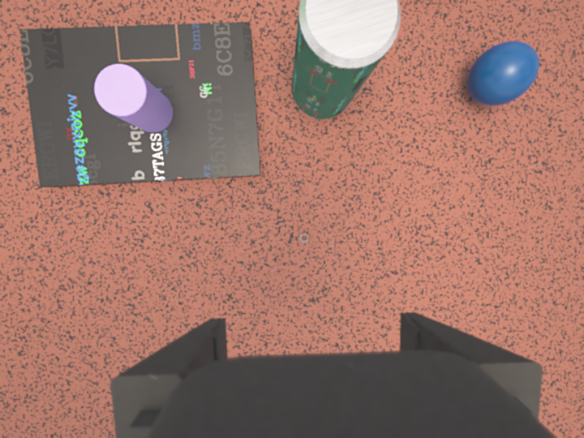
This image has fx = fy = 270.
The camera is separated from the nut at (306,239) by 298 mm.
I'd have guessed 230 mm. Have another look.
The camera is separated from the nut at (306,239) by 298 mm.
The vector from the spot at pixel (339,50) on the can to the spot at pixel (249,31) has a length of 148 mm.
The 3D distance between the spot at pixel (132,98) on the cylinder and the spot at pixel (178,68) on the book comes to 76 mm.
